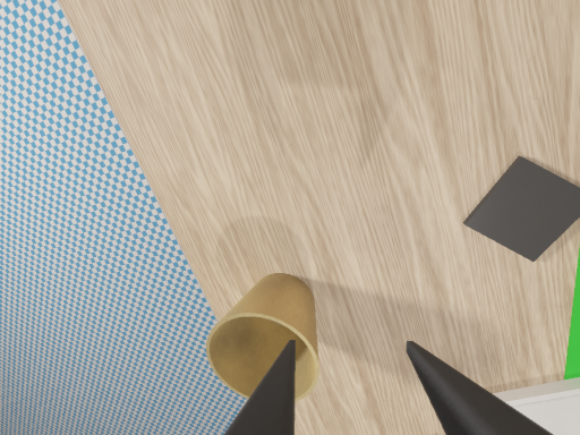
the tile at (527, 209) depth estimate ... 9 inches
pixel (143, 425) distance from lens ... 71 inches
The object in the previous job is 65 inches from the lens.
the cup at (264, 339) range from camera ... 11 inches
